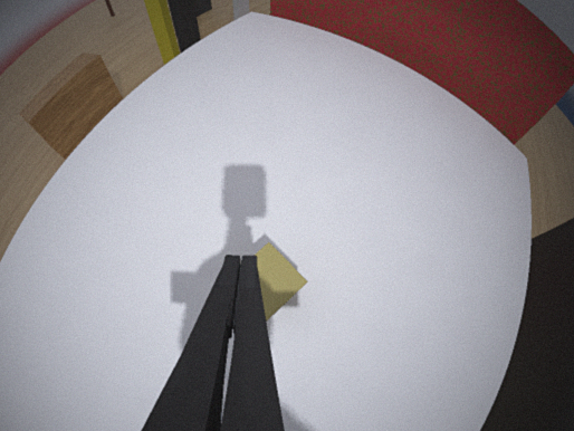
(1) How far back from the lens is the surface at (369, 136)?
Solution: I'd estimate 27.3 cm.
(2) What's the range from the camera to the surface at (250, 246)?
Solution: Depth: 21.1 cm.
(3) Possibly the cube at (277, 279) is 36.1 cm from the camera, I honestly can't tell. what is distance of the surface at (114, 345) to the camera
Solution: Estimated at 16.2 cm.
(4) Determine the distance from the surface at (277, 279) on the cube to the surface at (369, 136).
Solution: About 19.9 cm, straight-line.
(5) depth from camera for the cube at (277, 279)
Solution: Somewhere near 16.4 cm.
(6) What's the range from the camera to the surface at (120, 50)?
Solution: That's 137.2 cm.
